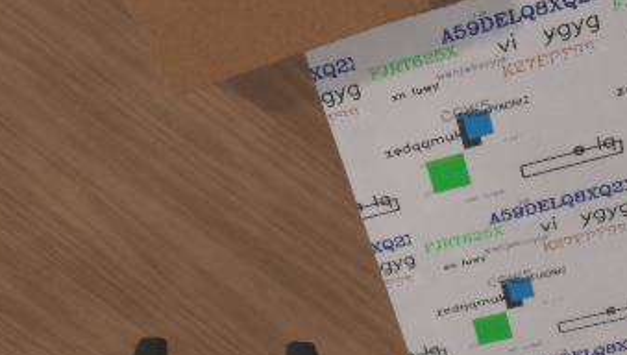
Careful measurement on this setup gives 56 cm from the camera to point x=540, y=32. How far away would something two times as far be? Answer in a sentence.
That comes to 112 cm.
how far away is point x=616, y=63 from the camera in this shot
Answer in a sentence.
The camera is 57.4 cm from point x=616, y=63.
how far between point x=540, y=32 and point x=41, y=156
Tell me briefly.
Straight line: 28.3 cm.
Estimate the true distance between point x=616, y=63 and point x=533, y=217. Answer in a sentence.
It comes to 10.7 cm.
